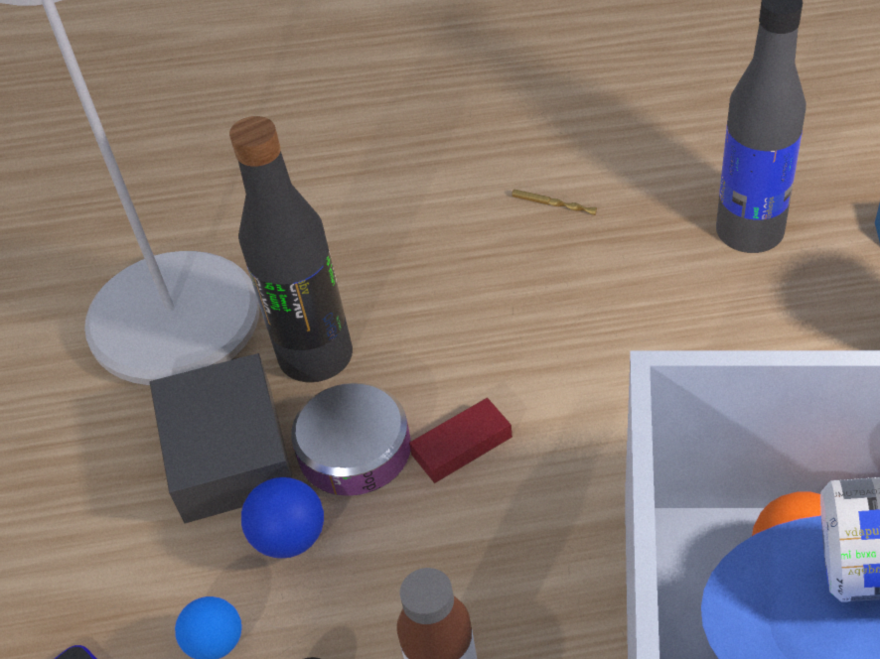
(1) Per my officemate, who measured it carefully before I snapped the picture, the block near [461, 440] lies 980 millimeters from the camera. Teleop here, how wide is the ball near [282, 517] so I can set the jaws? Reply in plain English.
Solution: 57 millimeters
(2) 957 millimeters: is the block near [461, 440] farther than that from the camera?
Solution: yes
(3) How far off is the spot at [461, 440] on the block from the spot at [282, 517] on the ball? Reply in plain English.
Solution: 155 millimeters
